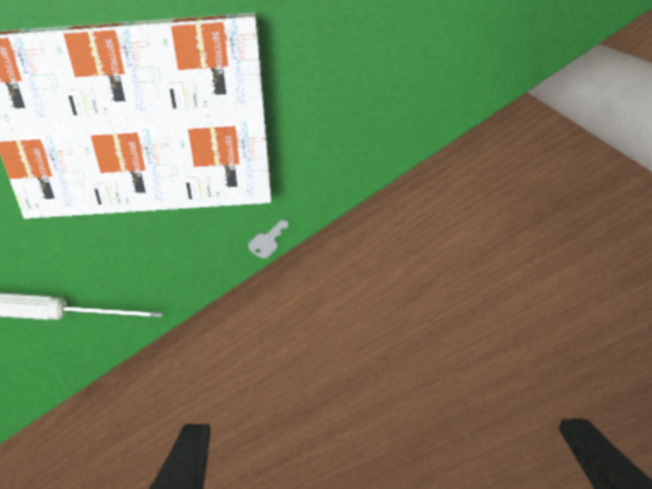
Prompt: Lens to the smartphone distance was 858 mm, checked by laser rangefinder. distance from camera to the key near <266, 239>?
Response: 393 mm

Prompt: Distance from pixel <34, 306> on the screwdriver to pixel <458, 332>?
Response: 1159 mm

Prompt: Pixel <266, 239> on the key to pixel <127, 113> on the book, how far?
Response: 136 mm

